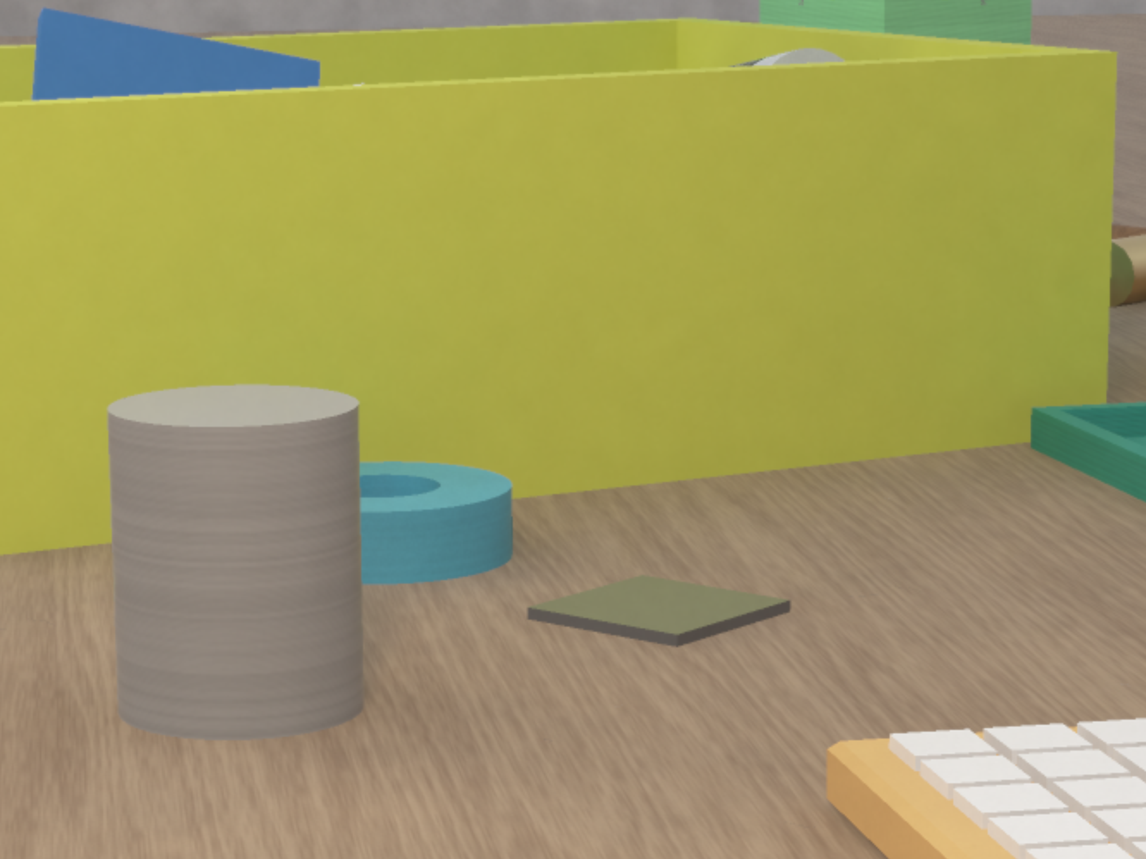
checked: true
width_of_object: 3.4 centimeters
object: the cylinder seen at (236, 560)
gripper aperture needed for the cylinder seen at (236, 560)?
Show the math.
Physical size: about 3.4 cm, as given
There's nothing to calculate: the width is 3.4 cm.
